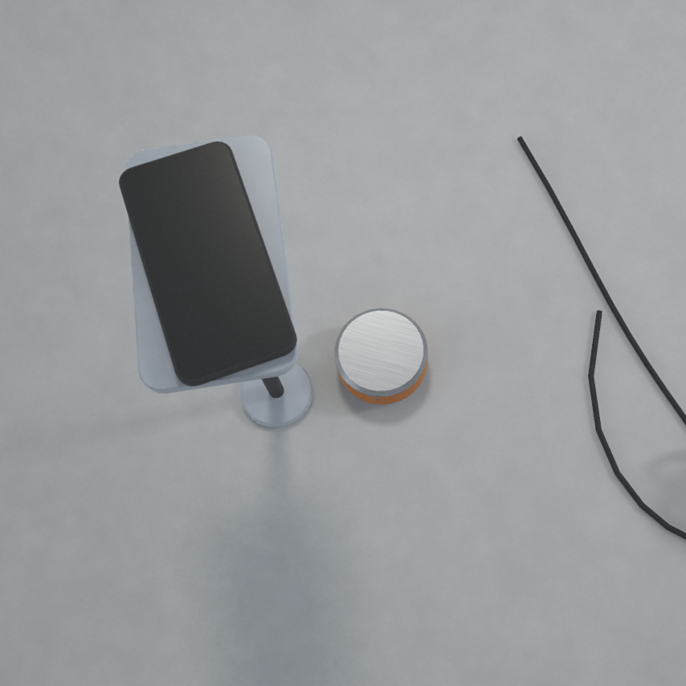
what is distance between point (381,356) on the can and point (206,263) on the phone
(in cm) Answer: About 29.3 centimetres
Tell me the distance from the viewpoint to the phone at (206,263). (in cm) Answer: About 56.9 centimetres
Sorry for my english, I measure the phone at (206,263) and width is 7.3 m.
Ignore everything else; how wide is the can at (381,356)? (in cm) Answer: About 8.3 centimetres
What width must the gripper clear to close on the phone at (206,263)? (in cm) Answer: Roughly 7.3 centimetres. The 7.3 m figure must have the wrong number or unit.
